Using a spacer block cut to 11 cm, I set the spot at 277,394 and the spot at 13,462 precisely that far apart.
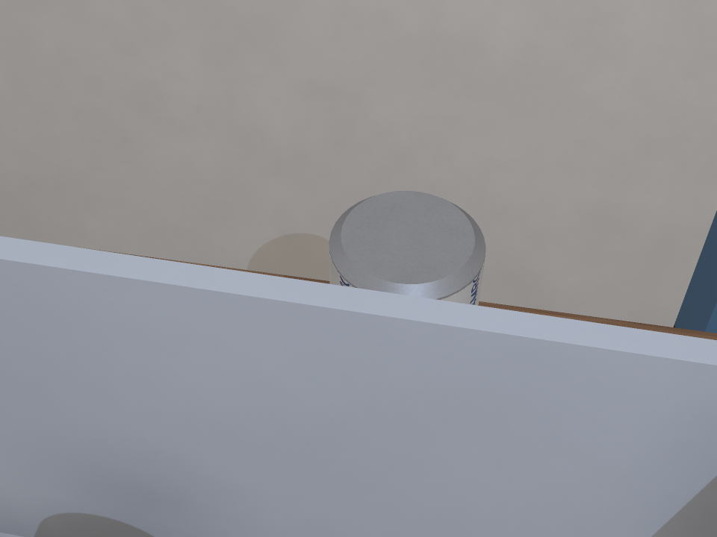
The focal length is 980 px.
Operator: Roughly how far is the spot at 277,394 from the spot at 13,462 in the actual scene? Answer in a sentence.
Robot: I get 11 cm.
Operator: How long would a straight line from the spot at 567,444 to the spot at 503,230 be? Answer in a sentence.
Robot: It comes to 41.5 cm.
